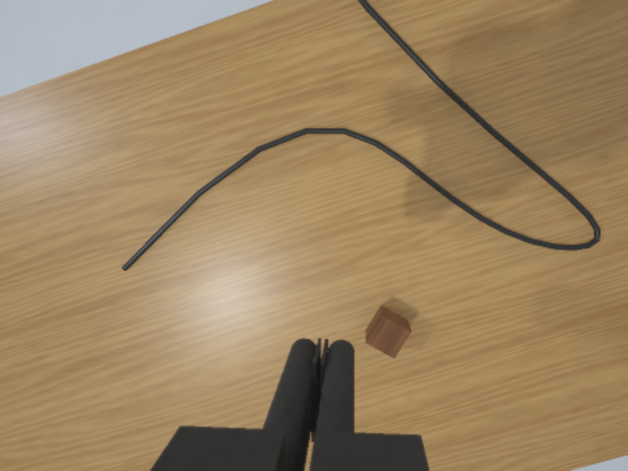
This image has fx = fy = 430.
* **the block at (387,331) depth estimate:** 0.23 m
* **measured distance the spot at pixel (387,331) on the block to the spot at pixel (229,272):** 0.1 m
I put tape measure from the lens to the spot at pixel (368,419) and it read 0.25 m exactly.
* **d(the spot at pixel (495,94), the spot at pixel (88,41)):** 0.21 m
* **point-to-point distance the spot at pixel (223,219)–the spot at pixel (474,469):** 0.21 m
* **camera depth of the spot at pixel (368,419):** 0.25 m
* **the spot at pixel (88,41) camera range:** 0.23 m
